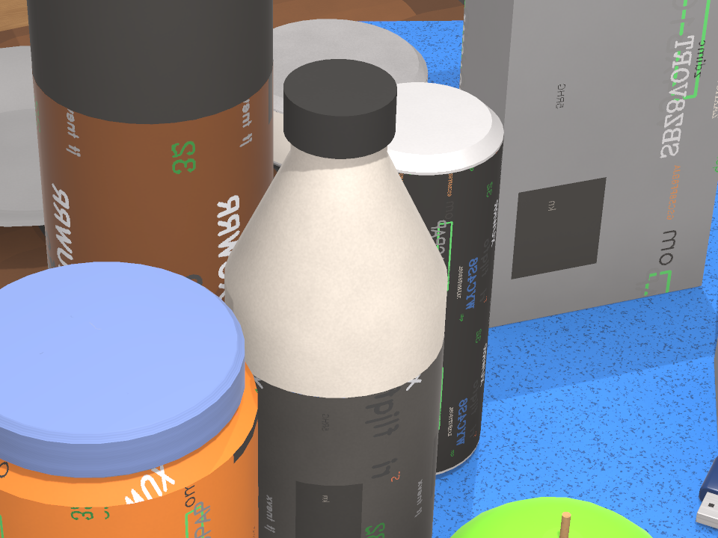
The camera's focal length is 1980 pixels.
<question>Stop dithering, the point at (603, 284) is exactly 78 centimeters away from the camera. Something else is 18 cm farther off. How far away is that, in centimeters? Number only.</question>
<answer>96</answer>
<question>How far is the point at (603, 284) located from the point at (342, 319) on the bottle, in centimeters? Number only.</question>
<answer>26.6</answer>
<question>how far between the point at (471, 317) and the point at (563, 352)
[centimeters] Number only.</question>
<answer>10.8</answer>
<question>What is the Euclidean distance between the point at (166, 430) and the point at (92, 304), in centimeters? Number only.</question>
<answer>5.5</answer>
